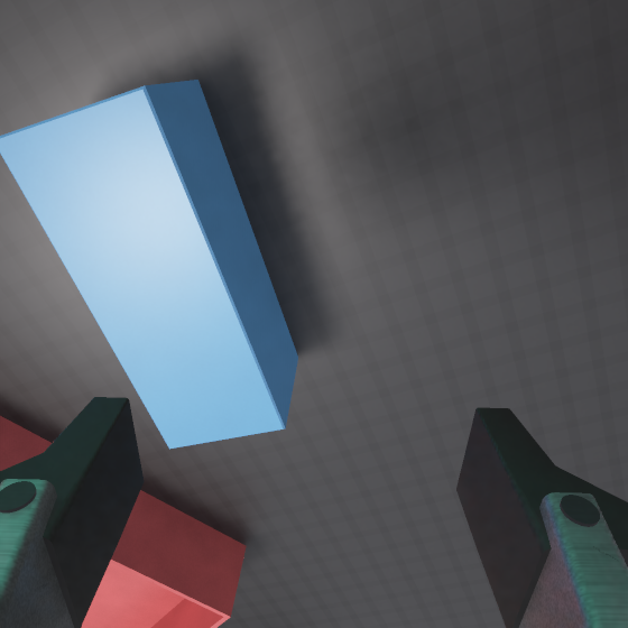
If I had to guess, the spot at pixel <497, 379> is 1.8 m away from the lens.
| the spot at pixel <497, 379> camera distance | 0.207 m |
